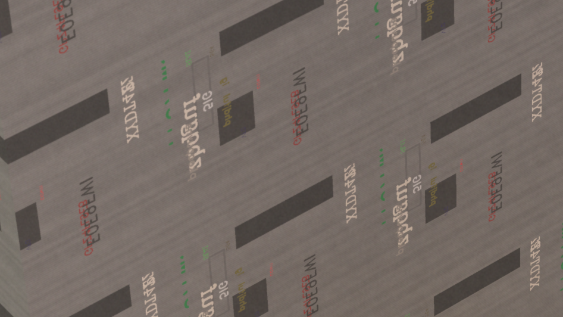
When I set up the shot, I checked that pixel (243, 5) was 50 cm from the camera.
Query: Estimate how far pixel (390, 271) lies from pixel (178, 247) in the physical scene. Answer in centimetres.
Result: The distance from pixel (178, 247) to pixel (390, 271) is 5.8 cm.
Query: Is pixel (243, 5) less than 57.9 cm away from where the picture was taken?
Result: yes
